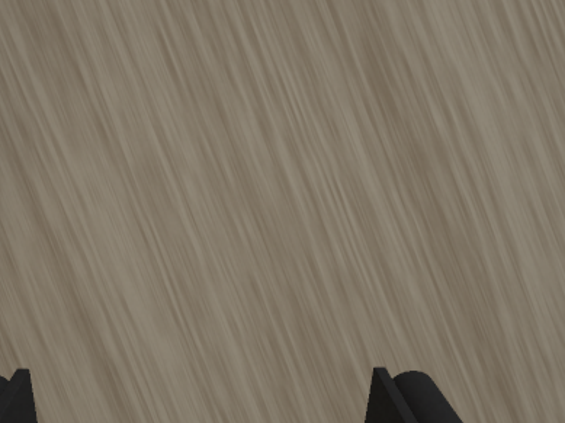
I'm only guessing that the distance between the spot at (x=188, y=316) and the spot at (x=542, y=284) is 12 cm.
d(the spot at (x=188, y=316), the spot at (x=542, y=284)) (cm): 15.9
